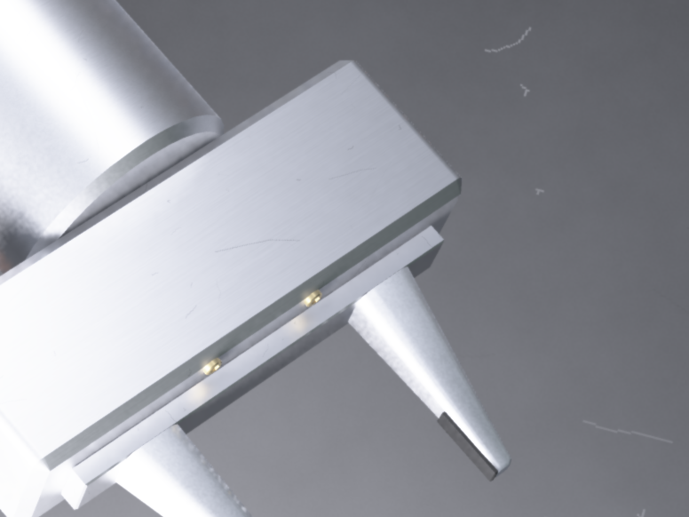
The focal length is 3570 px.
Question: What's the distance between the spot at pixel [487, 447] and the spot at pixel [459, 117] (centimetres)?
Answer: About 32.3 cm, straight-line.

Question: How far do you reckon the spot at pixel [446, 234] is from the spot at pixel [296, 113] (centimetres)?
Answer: That's roughly 27.5 cm.

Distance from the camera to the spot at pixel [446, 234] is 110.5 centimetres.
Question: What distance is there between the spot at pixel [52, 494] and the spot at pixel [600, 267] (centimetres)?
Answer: Straight line: 32.7 cm.

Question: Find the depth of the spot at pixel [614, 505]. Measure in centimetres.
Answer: The depth is 106.1 cm.

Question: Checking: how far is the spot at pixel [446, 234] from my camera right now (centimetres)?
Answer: The depth is 110.5 cm.

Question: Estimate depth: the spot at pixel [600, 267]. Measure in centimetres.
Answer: That's 110 cm.

